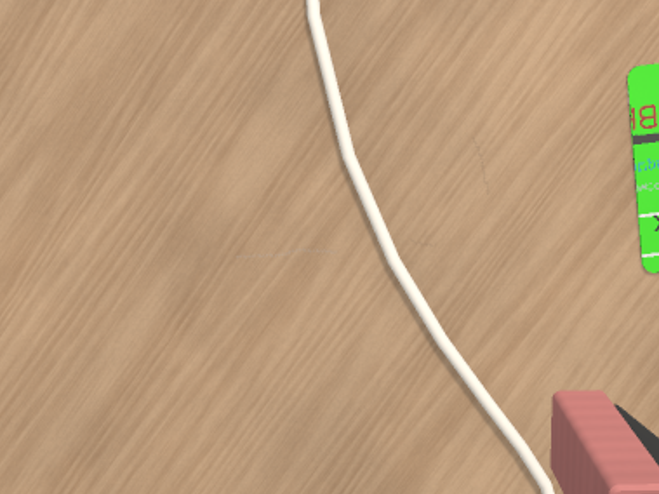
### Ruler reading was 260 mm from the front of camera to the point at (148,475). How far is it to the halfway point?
130 mm

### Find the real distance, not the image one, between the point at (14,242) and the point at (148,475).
71 mm

